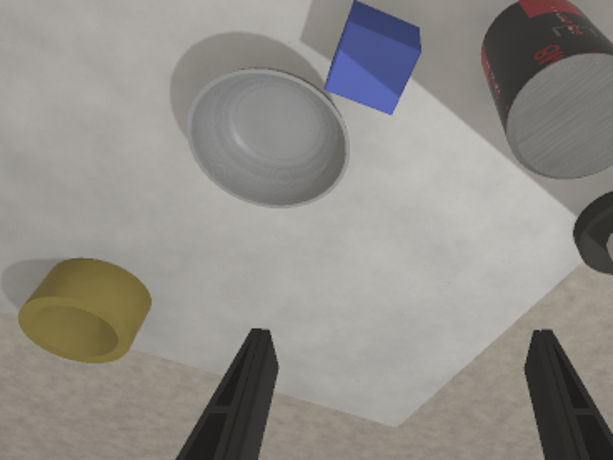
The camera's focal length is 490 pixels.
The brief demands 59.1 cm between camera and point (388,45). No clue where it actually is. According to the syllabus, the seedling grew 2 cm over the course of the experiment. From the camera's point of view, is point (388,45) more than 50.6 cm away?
no

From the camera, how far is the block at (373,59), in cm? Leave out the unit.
28.6

